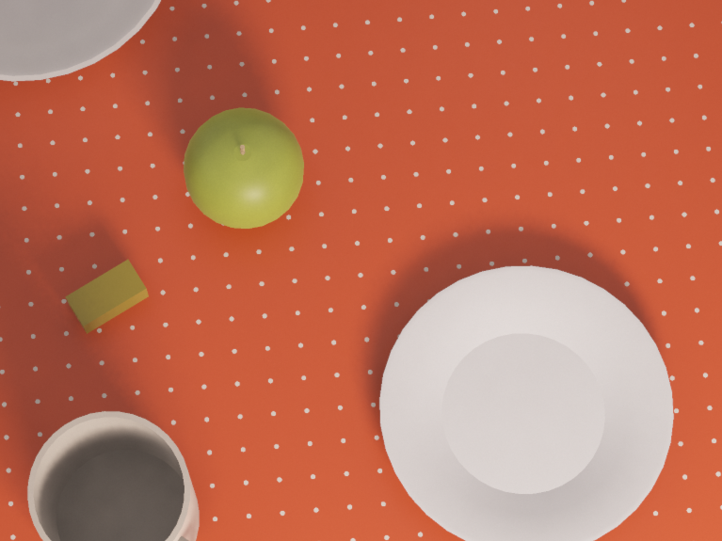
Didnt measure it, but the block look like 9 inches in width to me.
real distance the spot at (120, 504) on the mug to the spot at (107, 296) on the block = 5 inches
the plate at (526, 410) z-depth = 46 inches
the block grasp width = 1 inch
